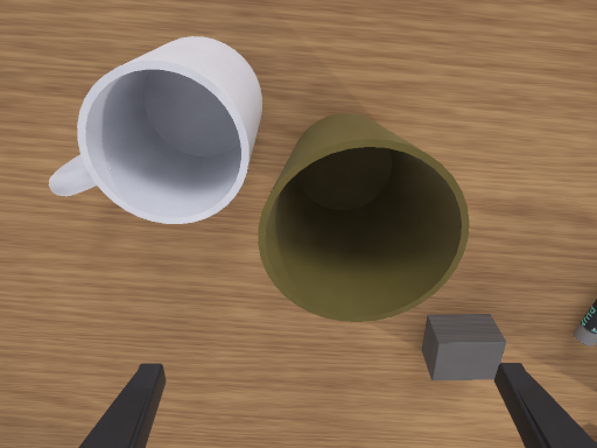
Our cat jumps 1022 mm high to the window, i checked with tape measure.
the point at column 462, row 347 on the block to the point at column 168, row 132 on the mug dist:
222 mm
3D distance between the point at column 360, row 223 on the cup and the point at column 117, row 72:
148 mm
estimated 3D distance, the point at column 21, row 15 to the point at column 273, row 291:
206 mm
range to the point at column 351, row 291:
214 mm
